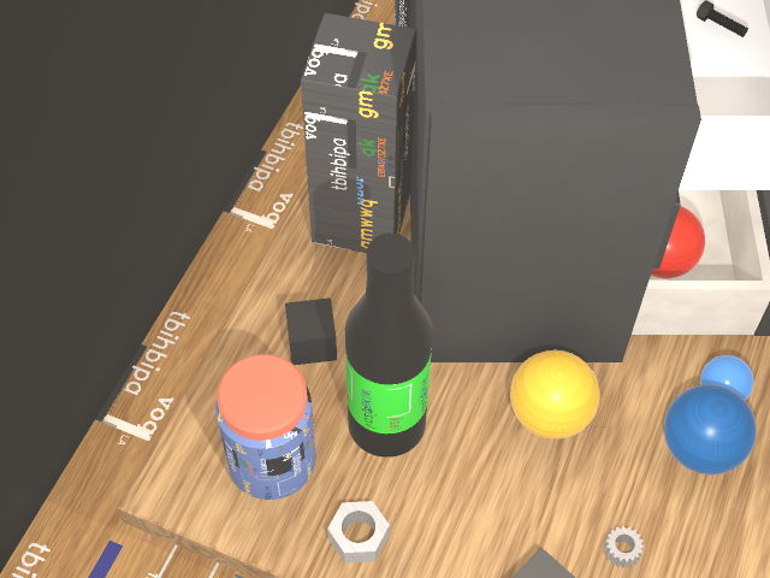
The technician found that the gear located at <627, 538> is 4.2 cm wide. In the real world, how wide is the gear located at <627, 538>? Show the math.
True size ≈ 4.2 cm (as stated)
No estimate is needed, so the answer is 4.2 cm.
